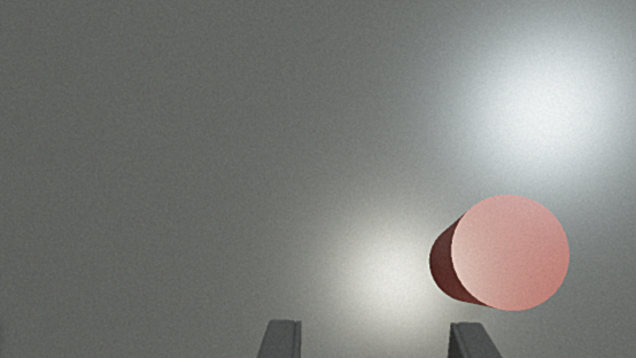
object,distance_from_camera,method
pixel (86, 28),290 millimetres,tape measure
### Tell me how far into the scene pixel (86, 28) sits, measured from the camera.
290 millimetres

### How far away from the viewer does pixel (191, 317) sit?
262 millimetres

